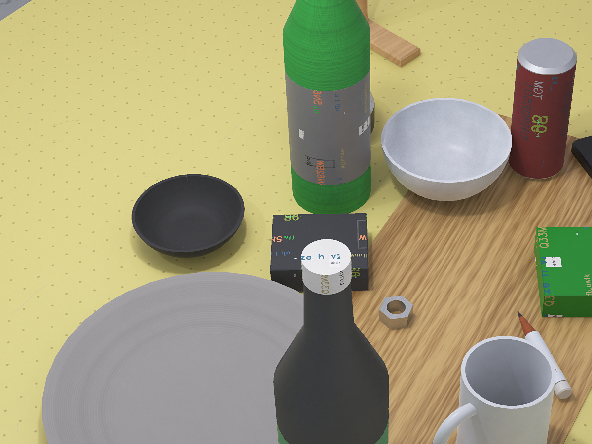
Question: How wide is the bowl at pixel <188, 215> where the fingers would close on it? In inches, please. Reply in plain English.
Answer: For the bowl at pixel <188, 215>, the width is 4.1 inches.

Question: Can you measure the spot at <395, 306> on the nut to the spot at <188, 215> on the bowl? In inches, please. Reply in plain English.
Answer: Between the spot at <395, 306> on the nut and the spot at <188, 215> on the bowl, the distance is 9 inches.

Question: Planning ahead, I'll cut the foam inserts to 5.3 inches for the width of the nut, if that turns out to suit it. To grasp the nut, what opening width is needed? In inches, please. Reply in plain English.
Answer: The nut has a width of 1.1 inches.

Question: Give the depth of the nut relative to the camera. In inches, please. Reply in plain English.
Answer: The depth of the nut is 45.8 inches.

